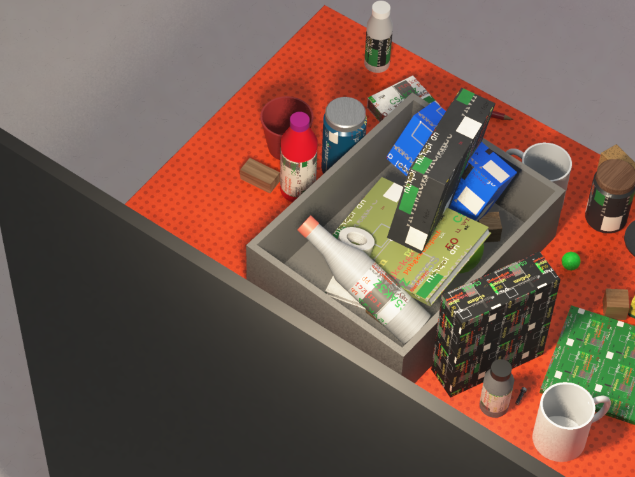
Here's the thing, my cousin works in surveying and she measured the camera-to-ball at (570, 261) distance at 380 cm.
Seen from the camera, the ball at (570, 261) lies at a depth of 380 cm.
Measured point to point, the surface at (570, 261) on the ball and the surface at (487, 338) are 38 cm apart.
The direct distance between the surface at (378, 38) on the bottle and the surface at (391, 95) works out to 13 cm.
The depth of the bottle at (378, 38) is 406 cm.
